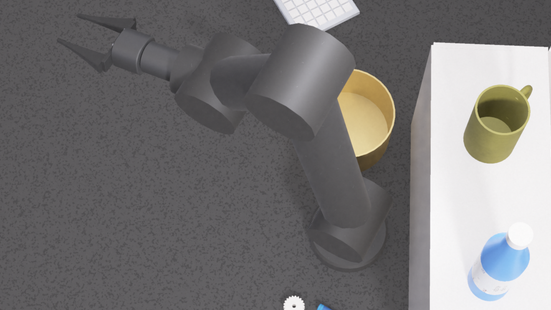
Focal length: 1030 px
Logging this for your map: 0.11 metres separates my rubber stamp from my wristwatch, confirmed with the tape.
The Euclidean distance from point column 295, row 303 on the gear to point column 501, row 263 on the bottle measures 0.54 metres.
